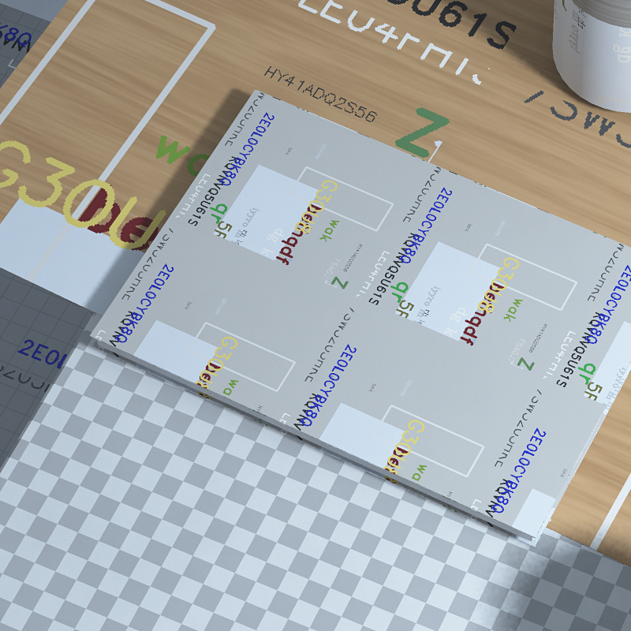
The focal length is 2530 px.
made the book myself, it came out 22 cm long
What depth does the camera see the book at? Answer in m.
1.126m from the camera.

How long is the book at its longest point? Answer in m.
It's 0.22m long.

